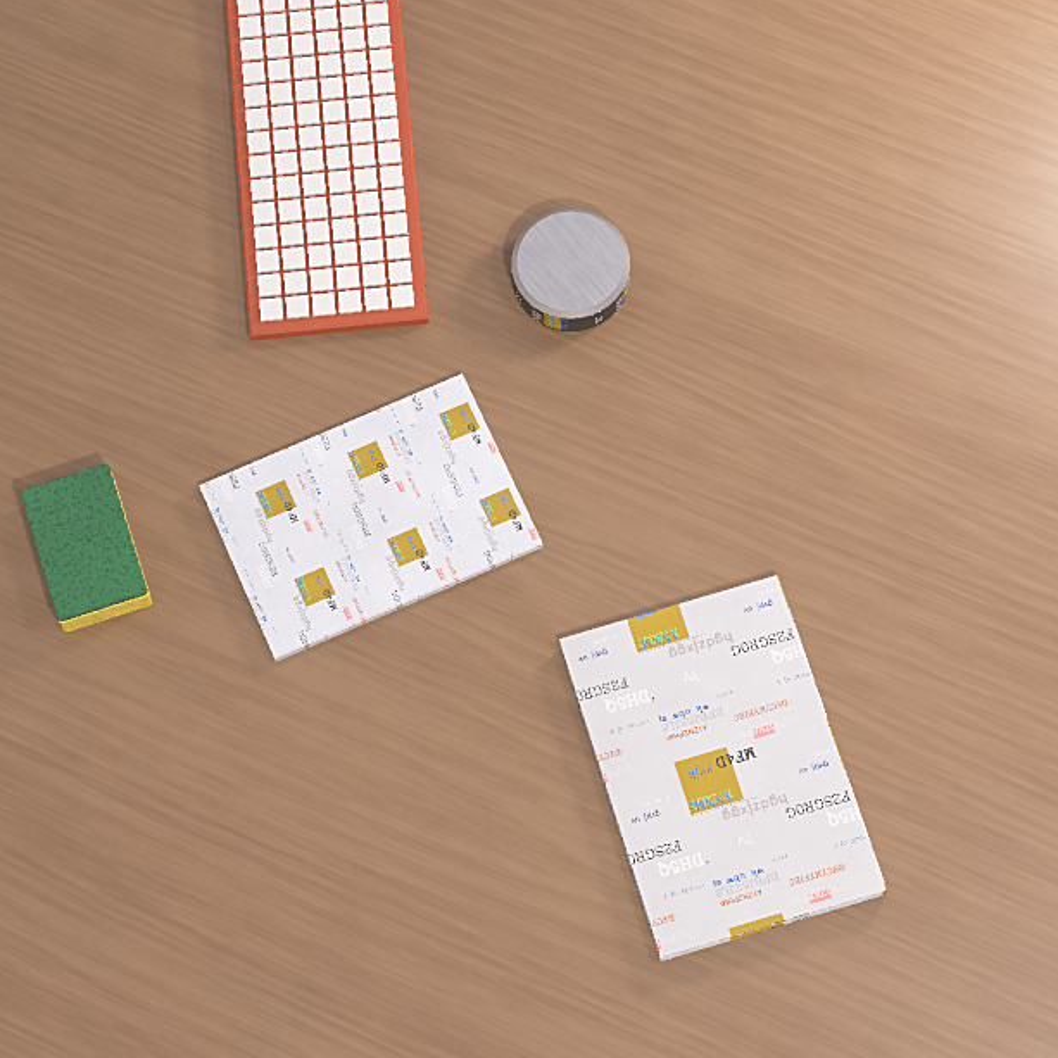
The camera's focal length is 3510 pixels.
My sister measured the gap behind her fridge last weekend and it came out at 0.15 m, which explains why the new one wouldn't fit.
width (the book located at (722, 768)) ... 0.16 m
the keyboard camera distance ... 2.6 m
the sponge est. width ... 0.07 m
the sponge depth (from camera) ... 2.47 m
